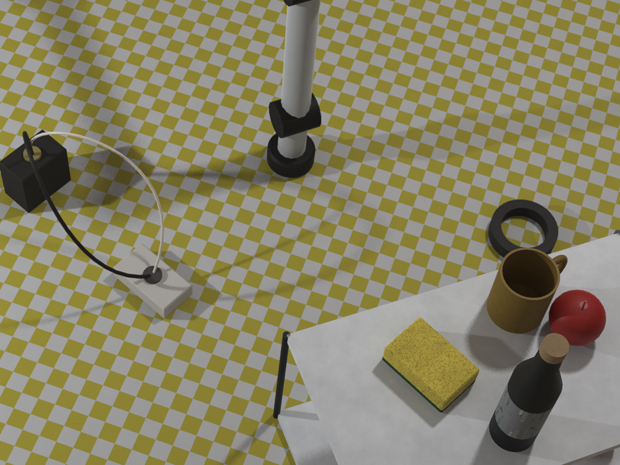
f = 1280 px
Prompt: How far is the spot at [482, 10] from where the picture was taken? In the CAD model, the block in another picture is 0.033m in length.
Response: Around 2.33m.

